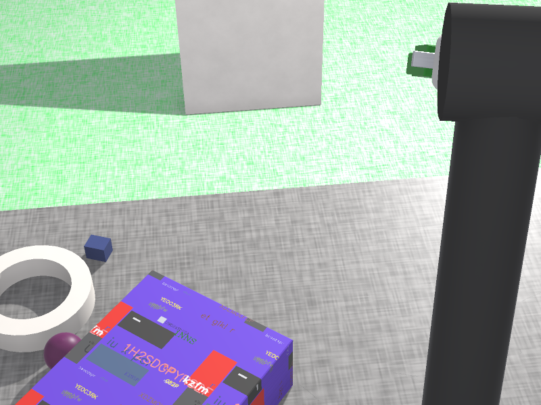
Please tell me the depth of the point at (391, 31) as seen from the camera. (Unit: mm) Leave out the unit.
2515
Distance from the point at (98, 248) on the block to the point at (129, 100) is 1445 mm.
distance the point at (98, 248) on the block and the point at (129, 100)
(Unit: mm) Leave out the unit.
1445
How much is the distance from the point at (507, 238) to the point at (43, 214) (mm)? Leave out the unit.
625
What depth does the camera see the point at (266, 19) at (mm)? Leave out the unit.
2075
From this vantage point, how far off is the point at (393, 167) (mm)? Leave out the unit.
2078
